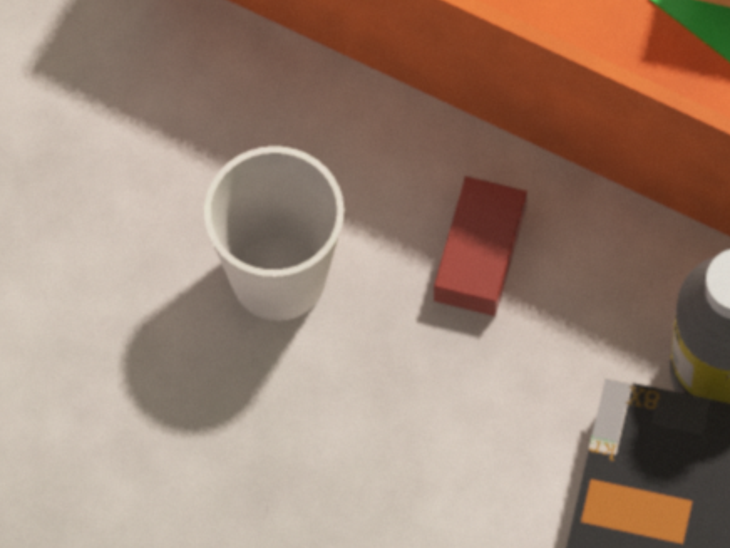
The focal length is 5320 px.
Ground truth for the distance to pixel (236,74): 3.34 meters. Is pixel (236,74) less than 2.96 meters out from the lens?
No.
